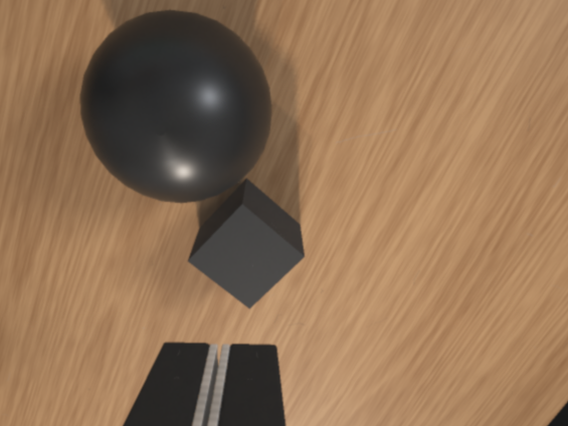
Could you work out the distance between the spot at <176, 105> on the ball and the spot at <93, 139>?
28 millimetres
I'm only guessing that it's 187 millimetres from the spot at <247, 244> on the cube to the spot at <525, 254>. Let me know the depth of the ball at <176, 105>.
122 millimetres
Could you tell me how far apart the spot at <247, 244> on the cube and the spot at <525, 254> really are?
118 millimetres
